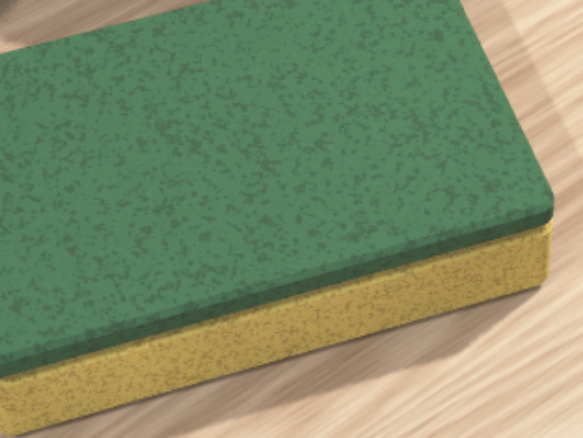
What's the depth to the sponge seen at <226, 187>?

approximately 39.1 cm

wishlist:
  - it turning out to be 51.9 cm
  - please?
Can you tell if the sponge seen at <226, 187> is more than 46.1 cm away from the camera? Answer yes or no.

no

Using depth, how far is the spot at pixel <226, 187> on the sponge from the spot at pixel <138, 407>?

approximately 4.1 cm

